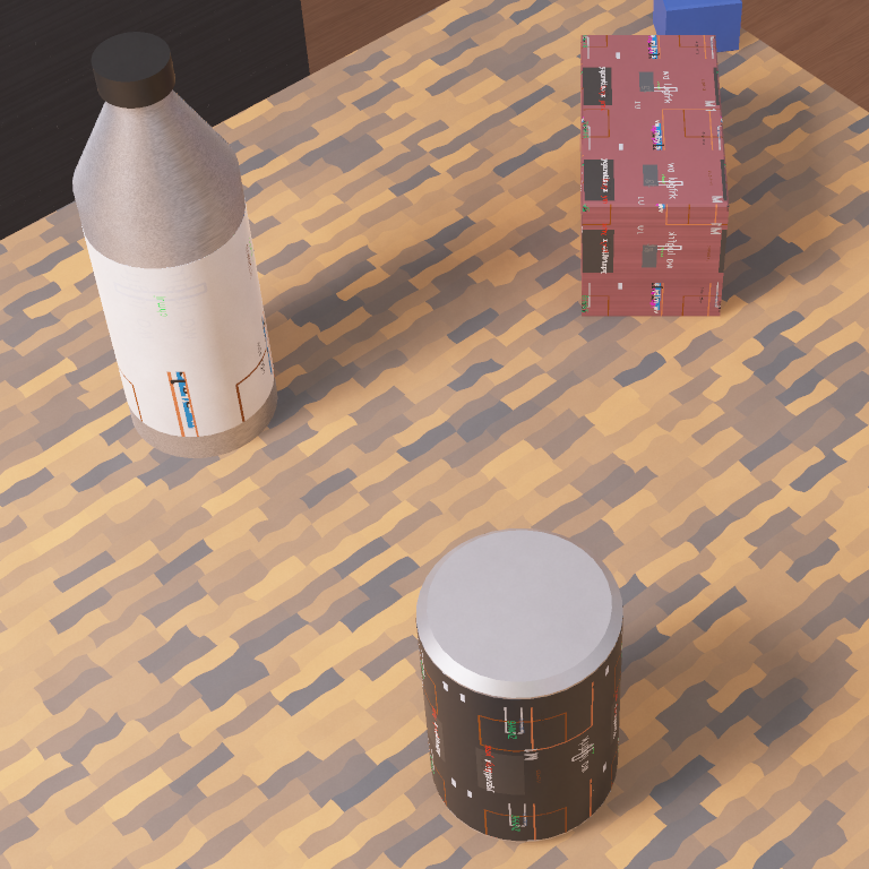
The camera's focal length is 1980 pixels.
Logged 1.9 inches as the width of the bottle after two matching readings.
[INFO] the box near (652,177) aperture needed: 1.9 inches
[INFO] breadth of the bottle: 1.9 inches
